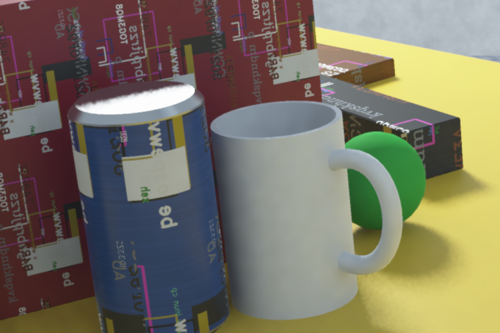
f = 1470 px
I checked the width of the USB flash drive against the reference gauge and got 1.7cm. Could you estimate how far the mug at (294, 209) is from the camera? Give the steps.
True size ≈ 9.4 cm
Edge pixels: (221, 218), (398, 196)
Size in pixels = sqrt((398 - 221)^2 + (218 - 196)^2) = 178 px
Distance from the camera = focal length * true size / size in pixels = 1470 * 9.4 / 178 = 77.6 cm
